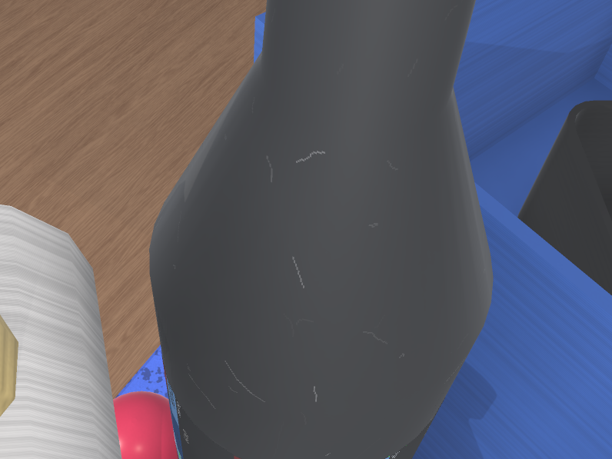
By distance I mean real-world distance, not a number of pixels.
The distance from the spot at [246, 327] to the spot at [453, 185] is 4.5 cm.
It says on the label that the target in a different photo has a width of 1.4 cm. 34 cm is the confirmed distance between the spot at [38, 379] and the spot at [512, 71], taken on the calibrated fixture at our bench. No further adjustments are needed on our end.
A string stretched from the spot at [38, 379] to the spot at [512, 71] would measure 34 cm.
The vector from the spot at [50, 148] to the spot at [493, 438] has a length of 117.2 cm.
